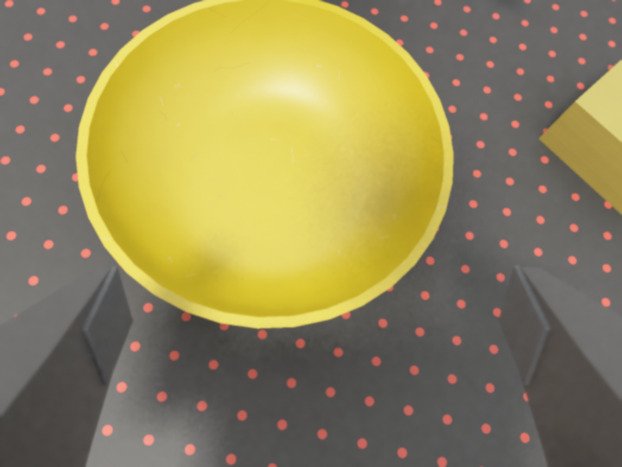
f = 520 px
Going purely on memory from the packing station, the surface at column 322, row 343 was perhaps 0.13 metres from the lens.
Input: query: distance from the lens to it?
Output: 0.18 metres.
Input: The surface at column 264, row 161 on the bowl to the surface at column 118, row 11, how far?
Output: 0.094 metres.
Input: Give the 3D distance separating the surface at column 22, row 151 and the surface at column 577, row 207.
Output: 0.214 metres.
